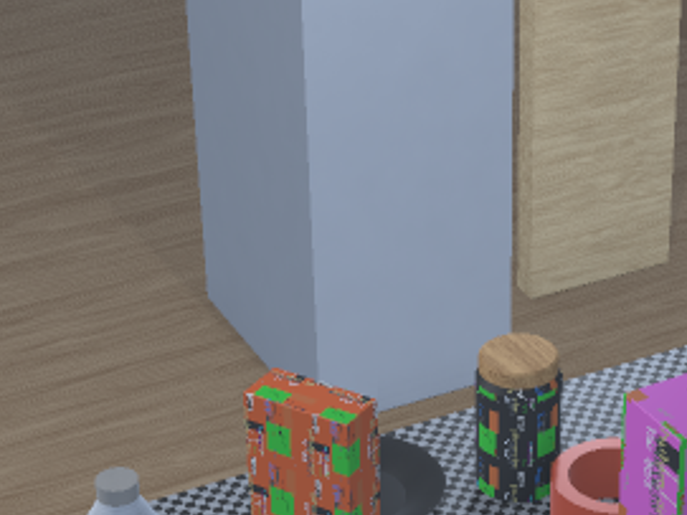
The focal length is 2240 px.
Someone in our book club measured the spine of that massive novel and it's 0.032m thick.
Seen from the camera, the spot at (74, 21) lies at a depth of 4.52m.
